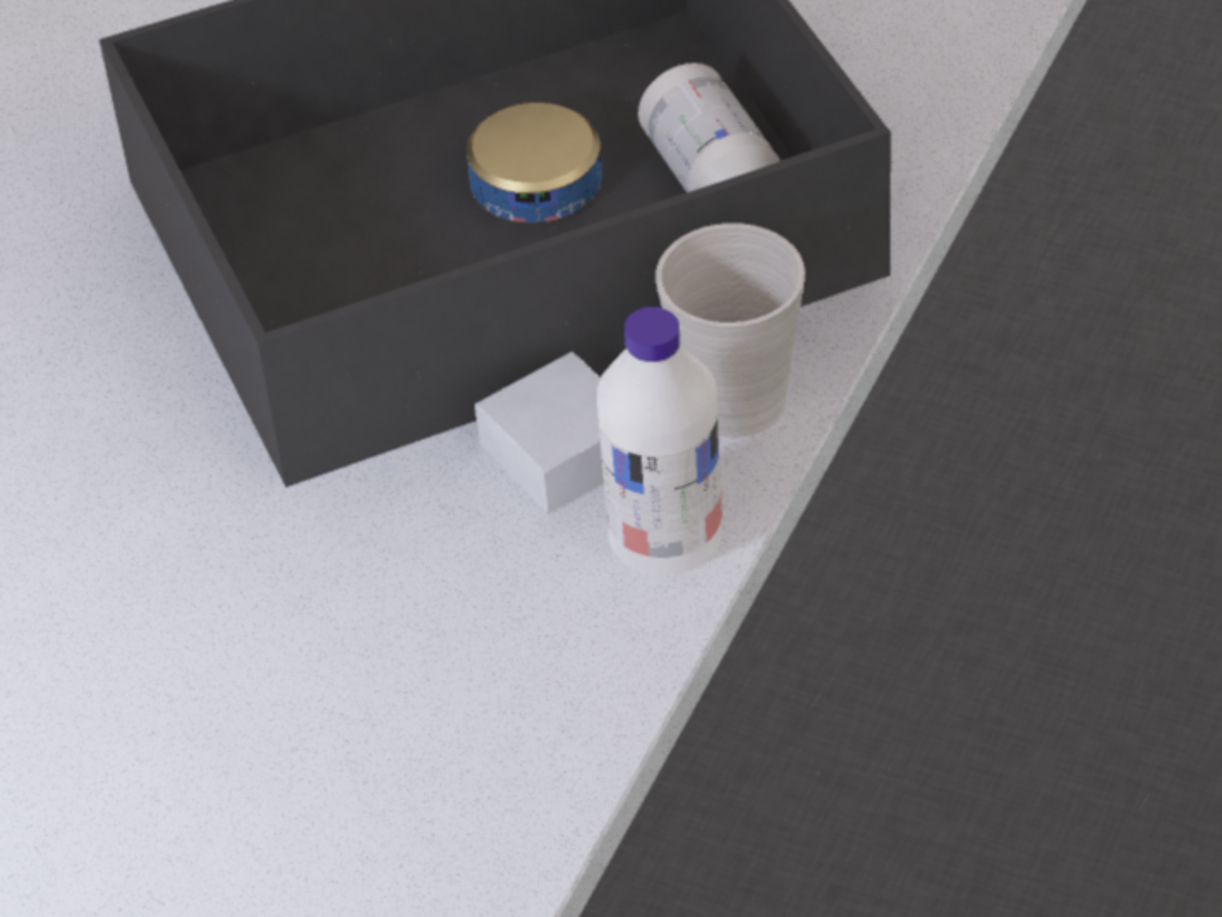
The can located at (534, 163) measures 0.08 meters across.
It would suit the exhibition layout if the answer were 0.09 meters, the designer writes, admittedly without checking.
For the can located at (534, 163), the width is 0.08 meters.
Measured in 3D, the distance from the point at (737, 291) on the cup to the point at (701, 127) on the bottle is 0.15 meters.
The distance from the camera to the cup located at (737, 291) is 1.9 meters.
